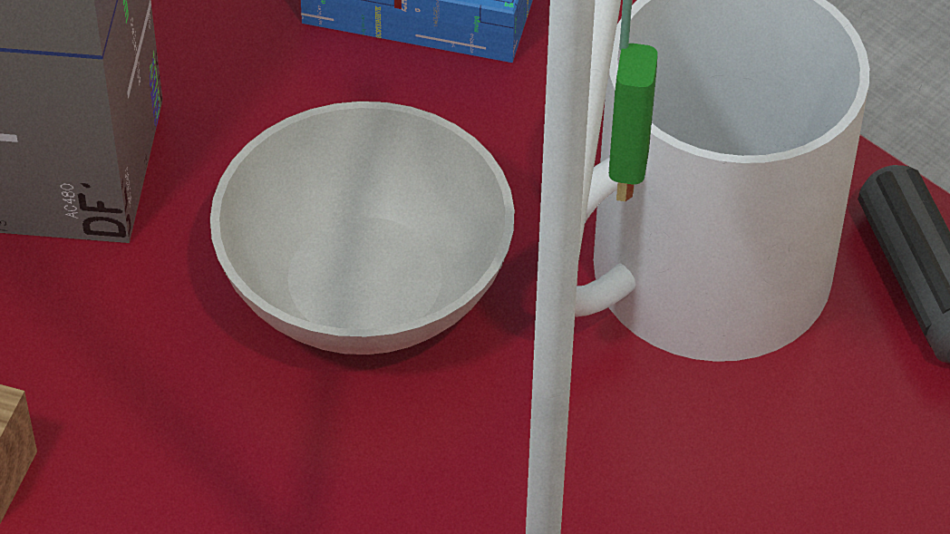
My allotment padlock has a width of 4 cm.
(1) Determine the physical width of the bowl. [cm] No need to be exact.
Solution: 10
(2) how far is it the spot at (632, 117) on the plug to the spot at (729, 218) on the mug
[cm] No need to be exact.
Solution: 11
